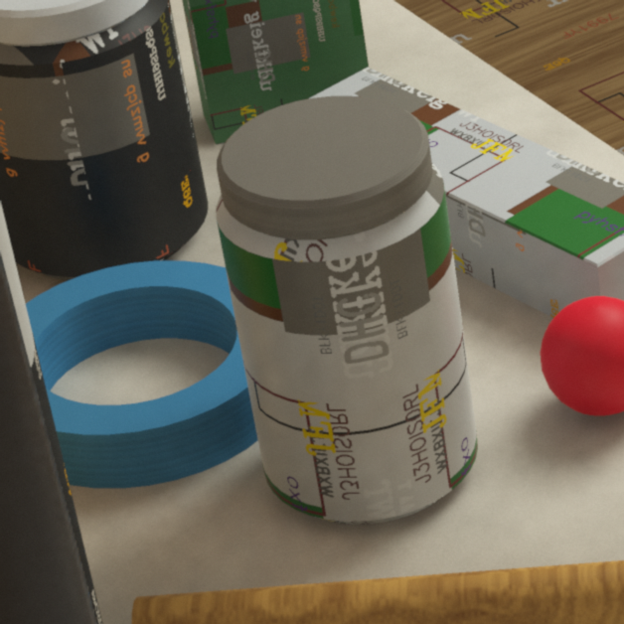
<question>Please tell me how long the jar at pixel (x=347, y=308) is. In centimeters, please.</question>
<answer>14.6</answer>
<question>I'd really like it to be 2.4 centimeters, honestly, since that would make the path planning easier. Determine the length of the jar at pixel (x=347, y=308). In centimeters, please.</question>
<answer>14.6</answer>
